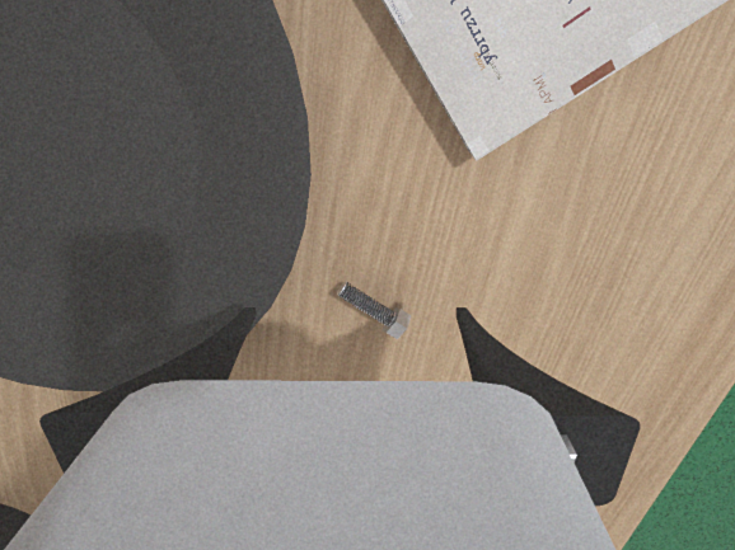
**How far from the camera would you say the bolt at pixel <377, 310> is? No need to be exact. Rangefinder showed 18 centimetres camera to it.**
18 centimetres.

